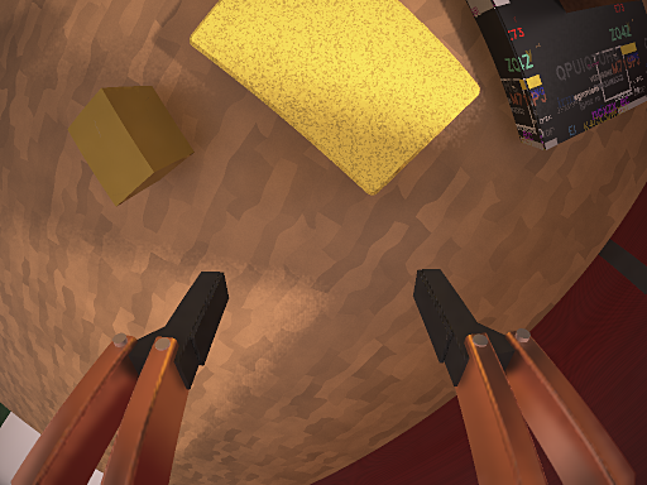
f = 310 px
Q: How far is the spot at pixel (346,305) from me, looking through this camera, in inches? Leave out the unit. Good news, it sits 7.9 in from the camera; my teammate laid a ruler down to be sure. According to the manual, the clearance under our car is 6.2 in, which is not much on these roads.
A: 7.9
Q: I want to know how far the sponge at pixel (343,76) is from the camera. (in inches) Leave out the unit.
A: 4.3
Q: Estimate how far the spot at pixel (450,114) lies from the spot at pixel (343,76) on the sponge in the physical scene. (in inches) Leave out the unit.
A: 1.8
